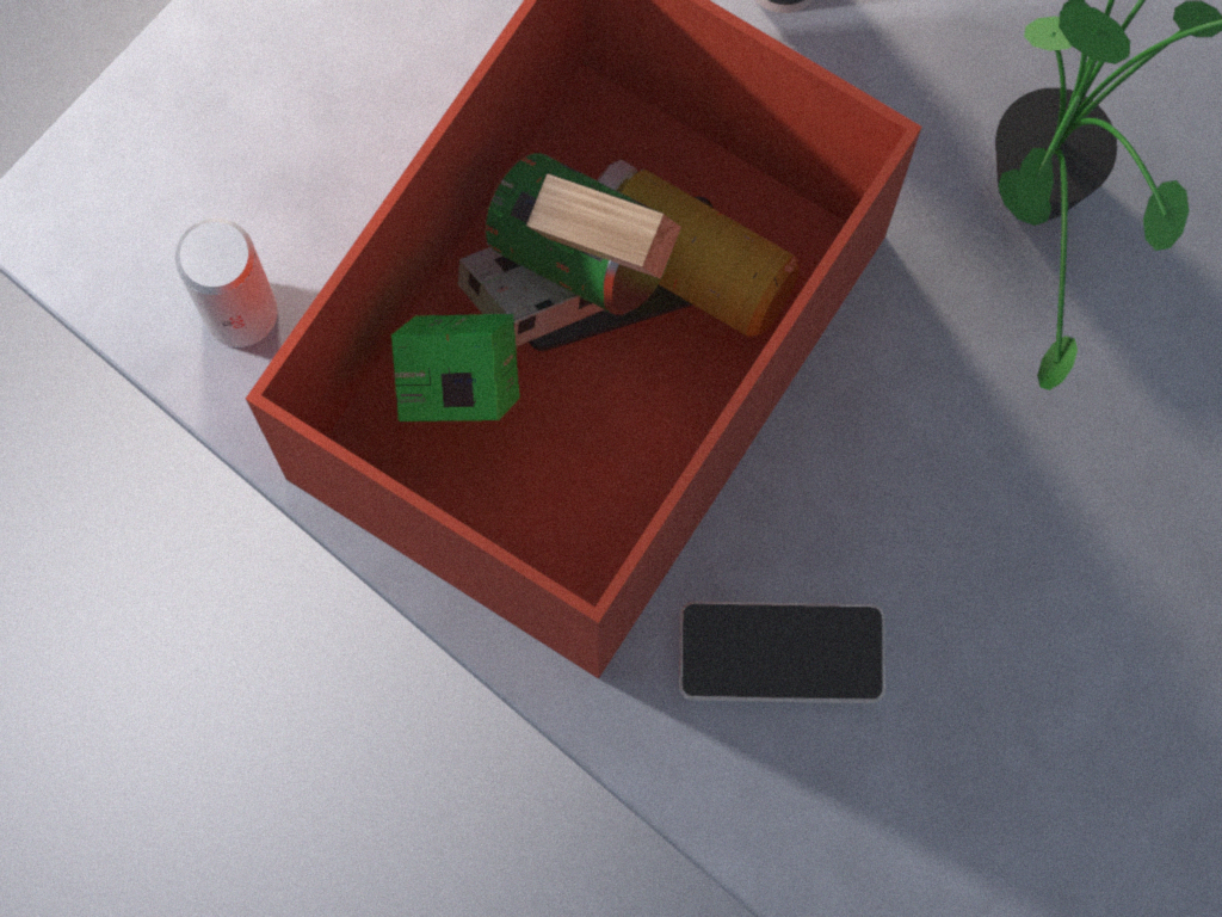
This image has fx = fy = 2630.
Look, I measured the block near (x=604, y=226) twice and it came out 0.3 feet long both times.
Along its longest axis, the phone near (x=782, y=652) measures 0.5 feet.
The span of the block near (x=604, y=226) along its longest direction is 0.3 feet.
